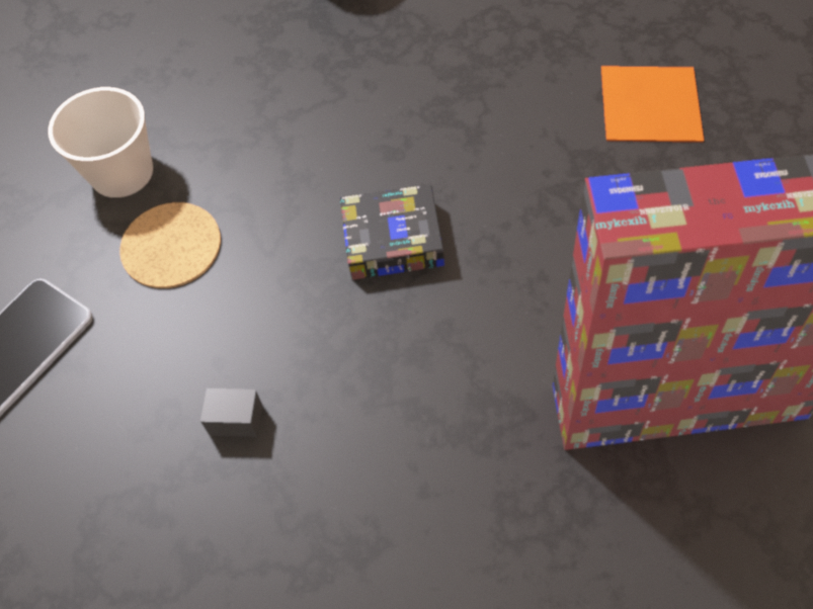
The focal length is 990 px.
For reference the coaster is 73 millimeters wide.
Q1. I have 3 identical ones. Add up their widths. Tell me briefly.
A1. Going by the figure you gave, it's 219 millimeters.

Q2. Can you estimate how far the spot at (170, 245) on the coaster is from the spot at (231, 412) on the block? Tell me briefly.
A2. Straight line: 160 millimeters.

